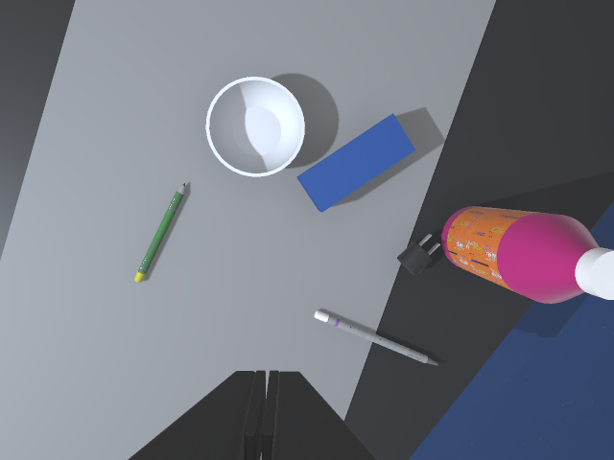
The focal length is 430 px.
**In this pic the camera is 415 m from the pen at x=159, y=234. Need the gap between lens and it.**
That 415 m doesn't fit this picture. I'd estimate 415mm.

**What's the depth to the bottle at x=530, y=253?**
301mm.

